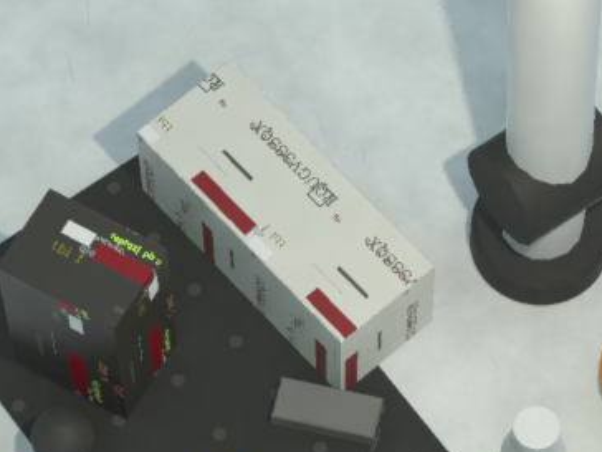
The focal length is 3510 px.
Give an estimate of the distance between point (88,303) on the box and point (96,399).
0.14 m
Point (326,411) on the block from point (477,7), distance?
0.34 m
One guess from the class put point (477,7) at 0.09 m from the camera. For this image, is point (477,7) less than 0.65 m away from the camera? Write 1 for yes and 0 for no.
0
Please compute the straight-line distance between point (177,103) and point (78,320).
0.2 m
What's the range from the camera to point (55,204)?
2.31 m
